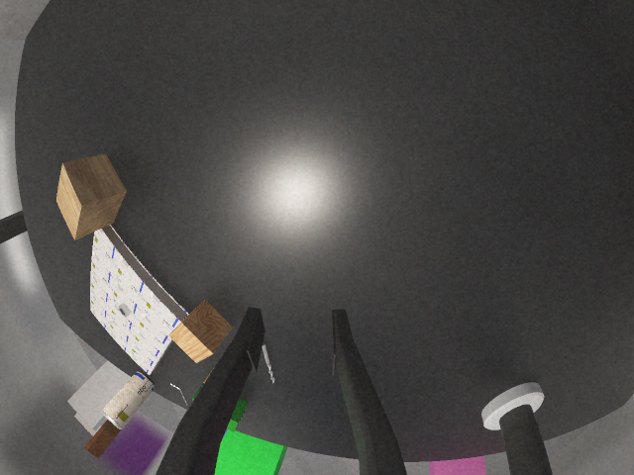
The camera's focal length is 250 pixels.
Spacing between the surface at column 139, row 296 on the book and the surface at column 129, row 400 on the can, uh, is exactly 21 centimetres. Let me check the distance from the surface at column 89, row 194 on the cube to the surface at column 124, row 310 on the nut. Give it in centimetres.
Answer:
12 centimetres
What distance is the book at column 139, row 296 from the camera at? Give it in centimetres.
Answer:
17 centimetres
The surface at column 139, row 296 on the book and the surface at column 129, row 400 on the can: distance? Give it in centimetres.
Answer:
21 centimetres
